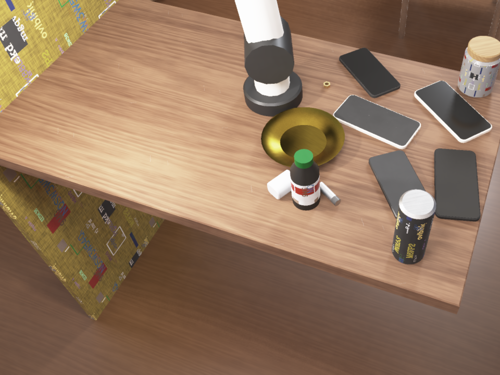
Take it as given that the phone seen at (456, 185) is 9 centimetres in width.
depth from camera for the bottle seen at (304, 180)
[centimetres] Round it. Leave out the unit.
104

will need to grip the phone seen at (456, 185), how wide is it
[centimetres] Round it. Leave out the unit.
9

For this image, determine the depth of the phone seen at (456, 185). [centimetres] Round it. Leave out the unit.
114

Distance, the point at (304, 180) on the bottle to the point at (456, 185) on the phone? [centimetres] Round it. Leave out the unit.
33

